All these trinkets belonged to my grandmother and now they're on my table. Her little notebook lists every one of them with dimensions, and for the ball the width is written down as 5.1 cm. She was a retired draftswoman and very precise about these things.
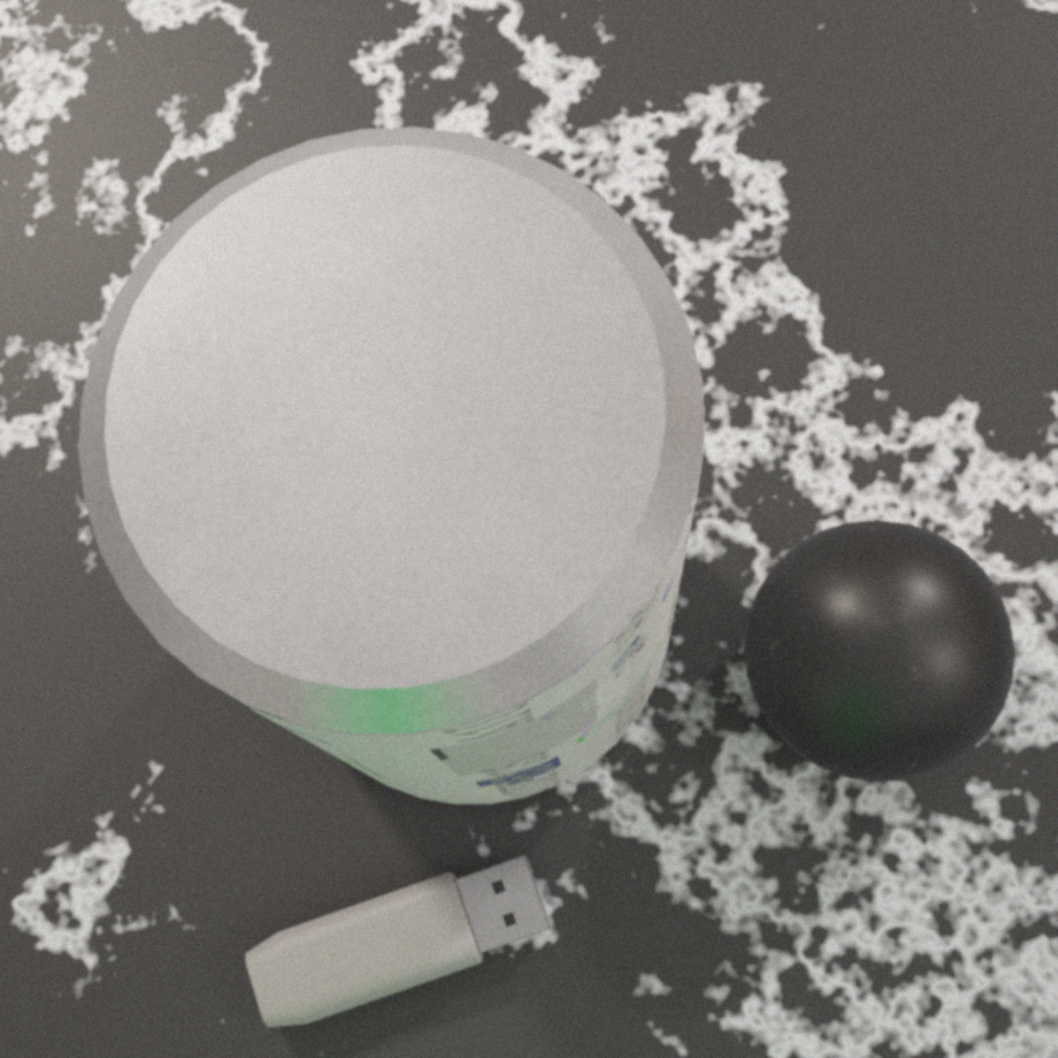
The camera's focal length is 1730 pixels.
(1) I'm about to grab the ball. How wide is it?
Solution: 5.1 cm
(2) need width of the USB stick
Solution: 1.9 cm
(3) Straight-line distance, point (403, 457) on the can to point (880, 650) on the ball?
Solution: 13.4 cm
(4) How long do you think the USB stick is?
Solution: 6.3 cm
